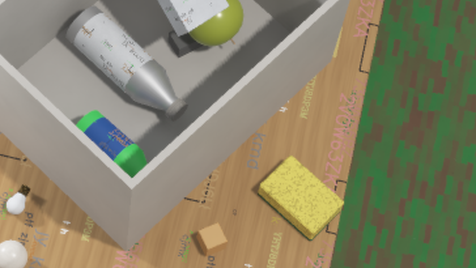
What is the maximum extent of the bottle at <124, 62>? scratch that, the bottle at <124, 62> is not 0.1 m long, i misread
0.19 m
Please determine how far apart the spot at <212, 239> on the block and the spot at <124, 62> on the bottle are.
0.27 m
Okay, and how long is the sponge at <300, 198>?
0.1 m
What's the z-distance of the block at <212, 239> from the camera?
2.24 m
